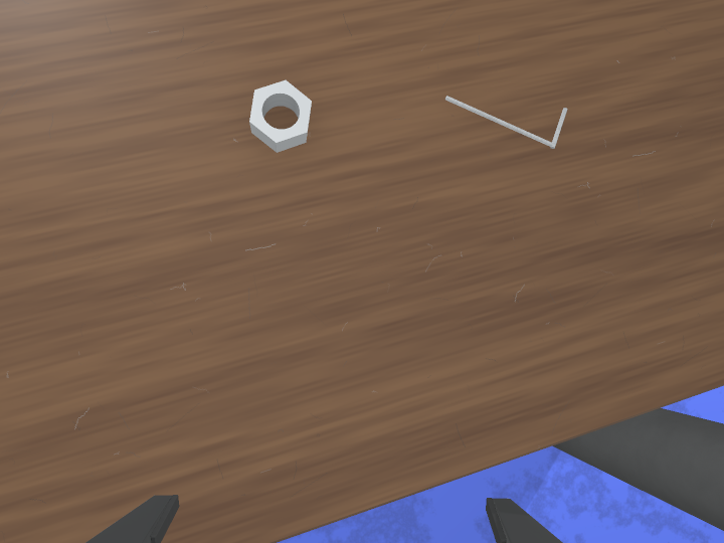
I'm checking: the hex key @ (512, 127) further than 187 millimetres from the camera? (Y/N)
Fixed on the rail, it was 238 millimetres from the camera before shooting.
Y
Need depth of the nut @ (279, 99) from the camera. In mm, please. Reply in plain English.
The camera is 216 millimetres from the nut @ (279, 99).
